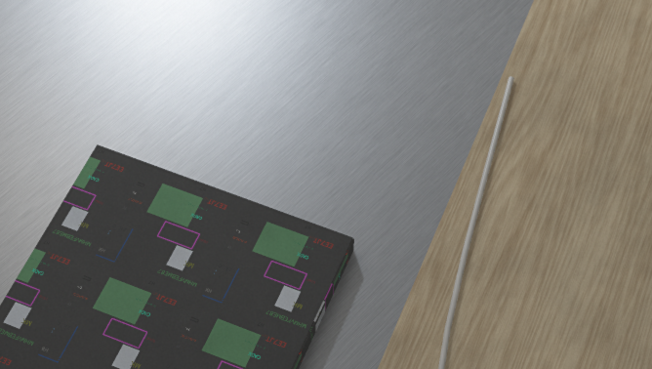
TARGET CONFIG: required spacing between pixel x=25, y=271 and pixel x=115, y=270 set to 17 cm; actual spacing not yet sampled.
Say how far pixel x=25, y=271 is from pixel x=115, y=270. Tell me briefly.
roughly 5 cm
